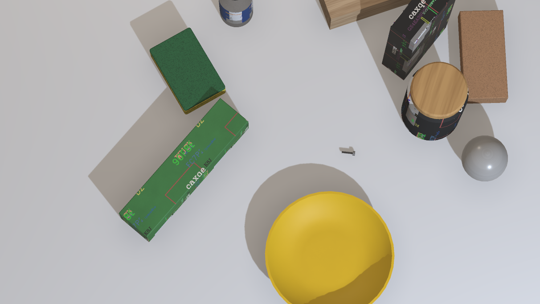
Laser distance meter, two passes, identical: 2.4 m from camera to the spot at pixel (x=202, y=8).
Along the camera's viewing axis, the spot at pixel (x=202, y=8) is 2.4 m out.
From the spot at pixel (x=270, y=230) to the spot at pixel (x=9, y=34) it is 0.46 m.
